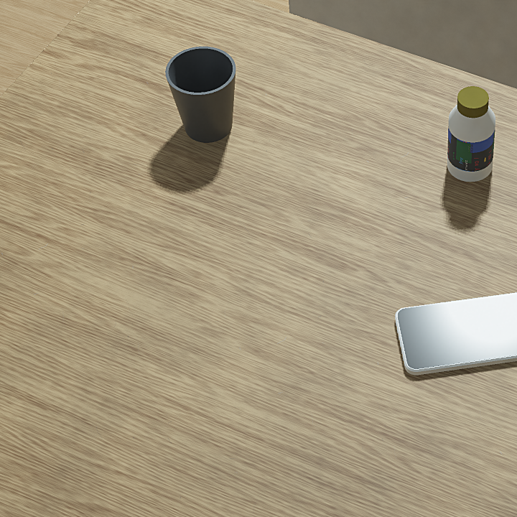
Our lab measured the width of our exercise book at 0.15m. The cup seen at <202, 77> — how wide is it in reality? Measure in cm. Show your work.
Depth ≈ 147.4 cm
Edges: (176, 103), (234, 84)
Span in pixels = √((234 − 176)² + (103 − 84)²) = 61 px
Focal length ≈ 1510 px
Physical span = depth × span in pixels / focal length = 147.4 × 61 / 1510 = 6.0 cm
